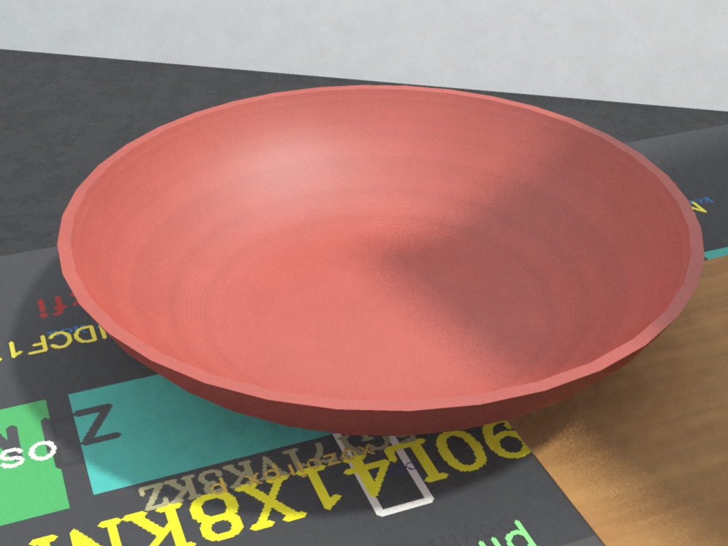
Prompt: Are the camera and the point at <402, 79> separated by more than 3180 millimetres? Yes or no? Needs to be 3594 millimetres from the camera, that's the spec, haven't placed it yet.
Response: No.

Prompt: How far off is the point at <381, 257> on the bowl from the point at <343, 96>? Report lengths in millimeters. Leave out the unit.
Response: 58

